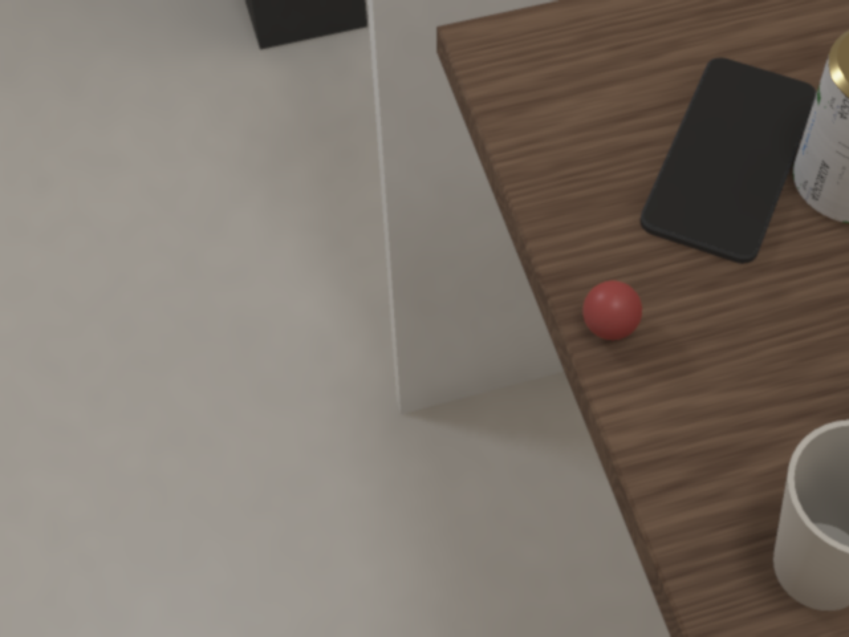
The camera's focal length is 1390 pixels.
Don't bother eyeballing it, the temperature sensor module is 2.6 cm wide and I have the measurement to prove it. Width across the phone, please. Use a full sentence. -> The phone has a width of 7.6 cm.
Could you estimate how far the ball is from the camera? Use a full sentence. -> The range from the camera to the ball is 80.4 cm.
